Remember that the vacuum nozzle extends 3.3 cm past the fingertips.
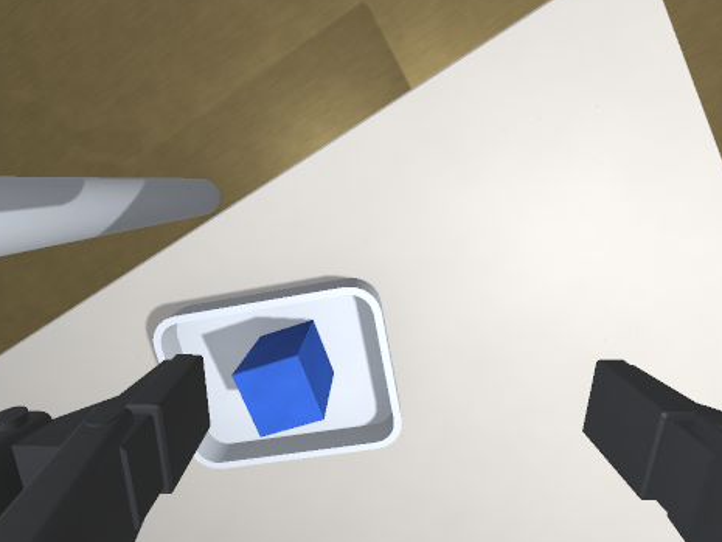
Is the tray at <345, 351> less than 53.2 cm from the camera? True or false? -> True.
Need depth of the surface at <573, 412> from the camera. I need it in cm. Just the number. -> 38.6
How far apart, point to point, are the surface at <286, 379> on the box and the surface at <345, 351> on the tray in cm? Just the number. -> 9
